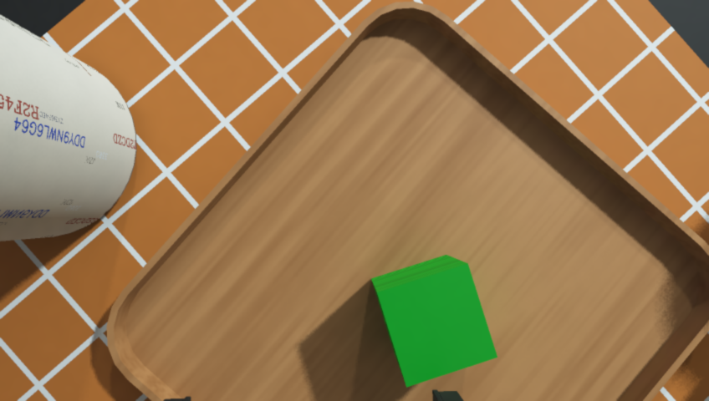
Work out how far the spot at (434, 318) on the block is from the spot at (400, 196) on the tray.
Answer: About 5.3 cm.
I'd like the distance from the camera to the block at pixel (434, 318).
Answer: About 14.8 cm.
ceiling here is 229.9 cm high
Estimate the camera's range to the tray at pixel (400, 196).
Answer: About 18 cm.
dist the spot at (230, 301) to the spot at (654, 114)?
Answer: About 19.6 cm.
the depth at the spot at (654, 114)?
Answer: About 18.7 cm.
